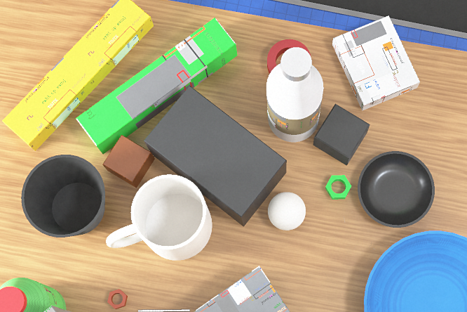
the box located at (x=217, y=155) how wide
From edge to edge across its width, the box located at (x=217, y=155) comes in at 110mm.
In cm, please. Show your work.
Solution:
Physical size ≈ 11.0 cm (given)
Answer: 11.0 cm
